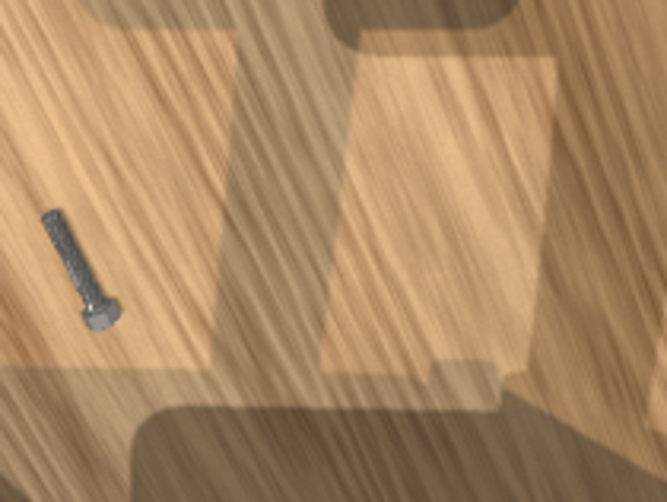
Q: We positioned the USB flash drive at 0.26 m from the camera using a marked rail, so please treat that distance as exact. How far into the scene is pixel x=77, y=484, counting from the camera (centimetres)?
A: Roughly 21 cm from the viewpoint.
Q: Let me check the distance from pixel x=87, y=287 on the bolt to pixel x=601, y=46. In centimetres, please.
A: roughly 7.8 cm
